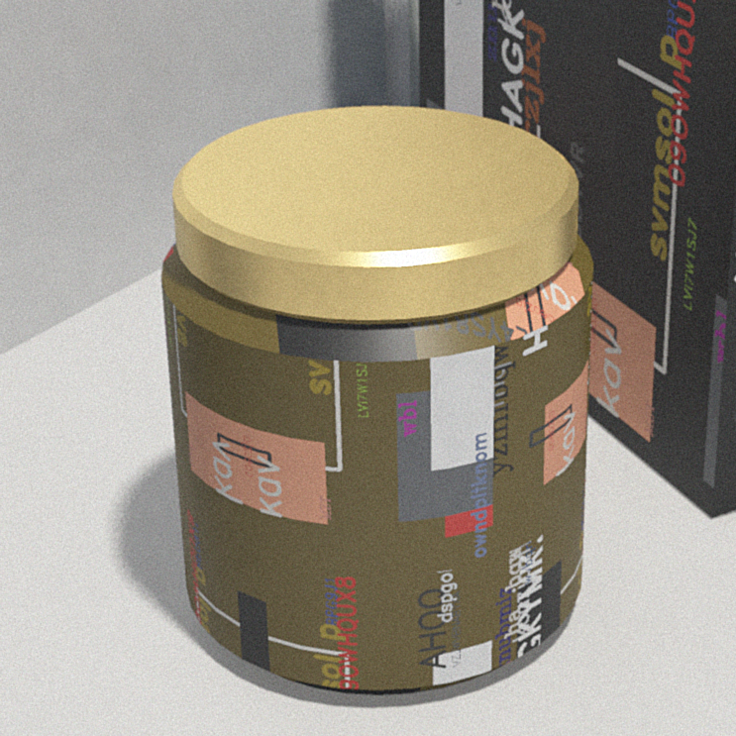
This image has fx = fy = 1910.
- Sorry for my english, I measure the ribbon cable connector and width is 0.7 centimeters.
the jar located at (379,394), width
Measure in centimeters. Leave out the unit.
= 8.6
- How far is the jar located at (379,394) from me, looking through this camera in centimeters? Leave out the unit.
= 36.2
